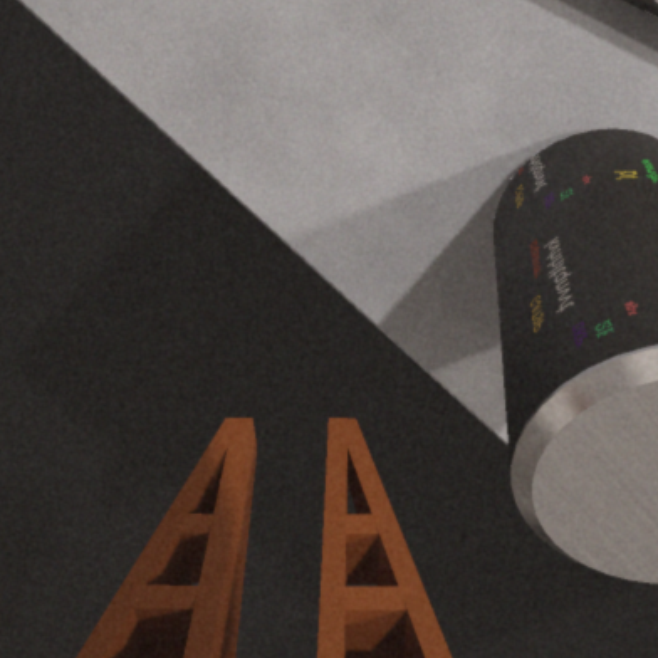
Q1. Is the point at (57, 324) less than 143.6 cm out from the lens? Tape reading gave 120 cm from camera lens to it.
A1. Yes.

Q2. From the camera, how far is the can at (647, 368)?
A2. Roughly 11.3 cm.

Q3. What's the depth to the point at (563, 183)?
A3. Roughly 17.3 cm.

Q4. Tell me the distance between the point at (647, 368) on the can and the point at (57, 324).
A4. Roughly 119.4 cm.

